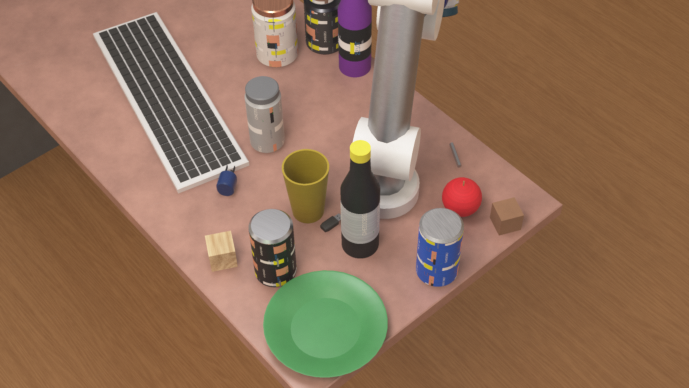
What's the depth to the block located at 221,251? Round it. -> 155 cm.
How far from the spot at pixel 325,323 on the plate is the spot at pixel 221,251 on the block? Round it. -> 20 cm.
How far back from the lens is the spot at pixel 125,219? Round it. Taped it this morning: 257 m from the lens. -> It looks closer to 257 cm, so I'd double-check that 257 m.
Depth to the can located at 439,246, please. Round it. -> 147 cm.
